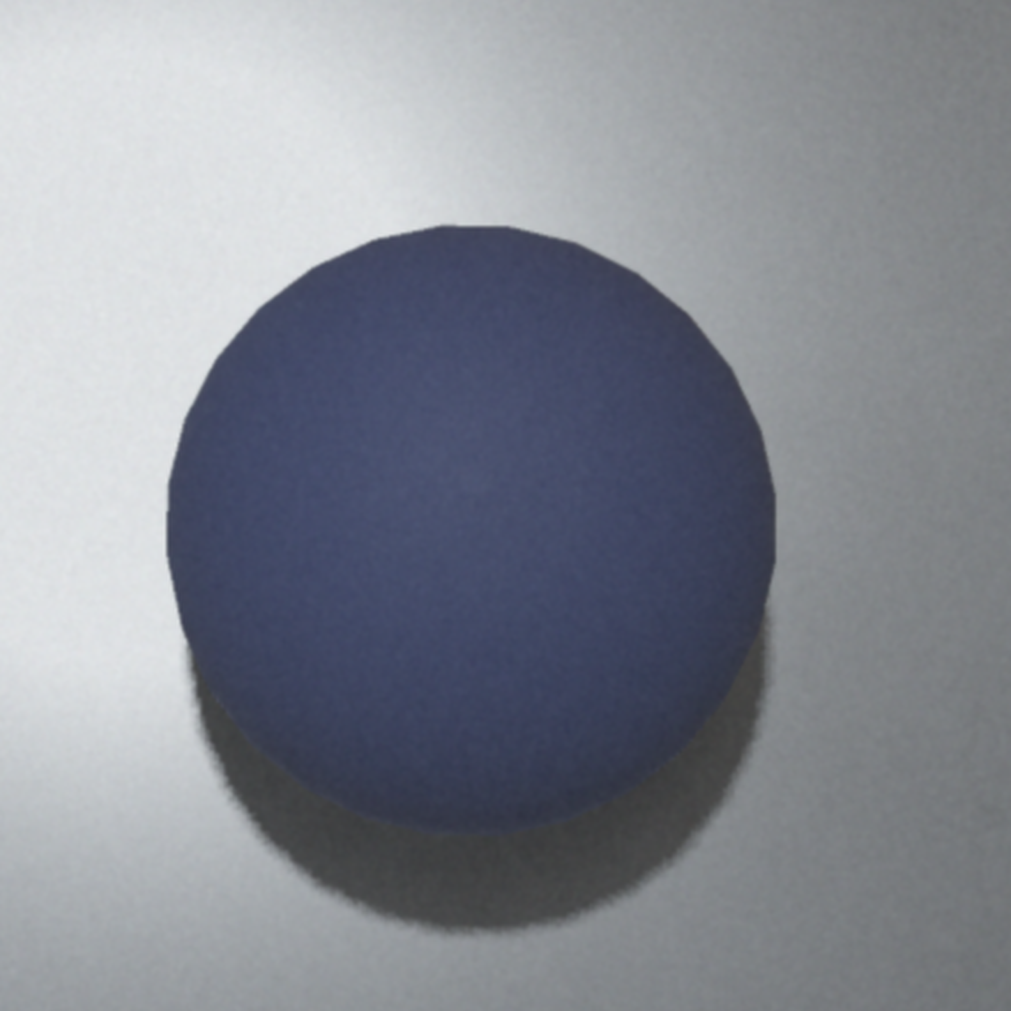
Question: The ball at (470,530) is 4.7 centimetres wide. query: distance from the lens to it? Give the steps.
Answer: Real size ≈ 4.7 cm (from the question)
Edge pixels: (166, 530), (774, 530)
Size in the image = 774 - 166 = 608 px
Focal length ≈ 5680 px
Distance from the camera = focal length · real size / size in the image = 5680 · 4.7 / 608 = 43.9 cm
